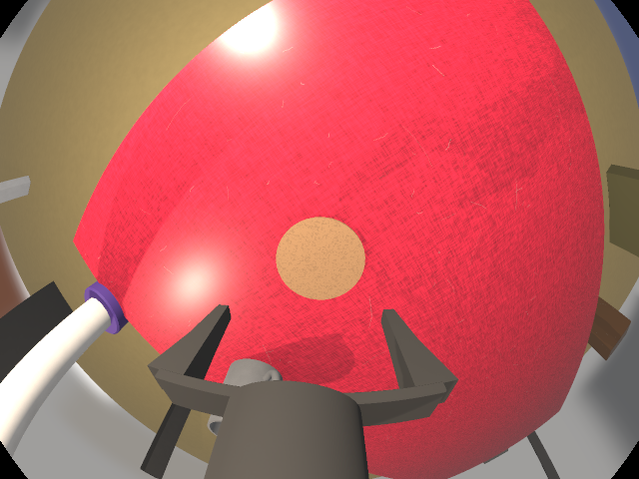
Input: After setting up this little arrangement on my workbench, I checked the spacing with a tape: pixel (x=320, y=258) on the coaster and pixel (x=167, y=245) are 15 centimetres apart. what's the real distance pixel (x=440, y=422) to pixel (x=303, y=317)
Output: 36.8 centimetres
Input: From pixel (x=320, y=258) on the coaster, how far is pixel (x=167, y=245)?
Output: 15 centimetres
